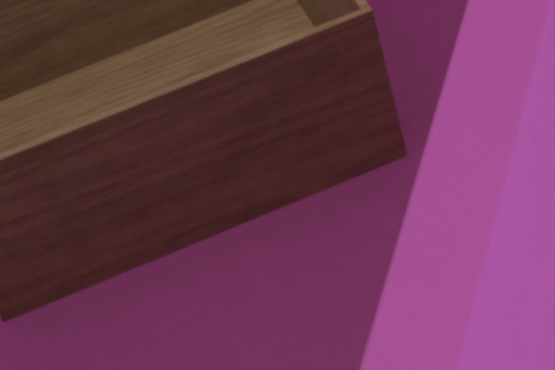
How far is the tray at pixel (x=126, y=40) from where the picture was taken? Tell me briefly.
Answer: Somewhere near 65.4 cm.
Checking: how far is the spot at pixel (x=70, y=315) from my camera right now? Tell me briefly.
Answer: 58.3 cm or so.
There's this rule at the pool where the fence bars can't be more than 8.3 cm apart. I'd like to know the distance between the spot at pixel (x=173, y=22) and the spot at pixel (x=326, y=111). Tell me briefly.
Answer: Around 8.8 cm, point to point.
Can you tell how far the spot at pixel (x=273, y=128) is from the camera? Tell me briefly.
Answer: It's 58 cm away.
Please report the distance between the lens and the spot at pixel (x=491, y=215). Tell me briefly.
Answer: Roughly 33.1 cm.
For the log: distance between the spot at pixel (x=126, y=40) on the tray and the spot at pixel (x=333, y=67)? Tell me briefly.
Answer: Just about 9.7 cm.
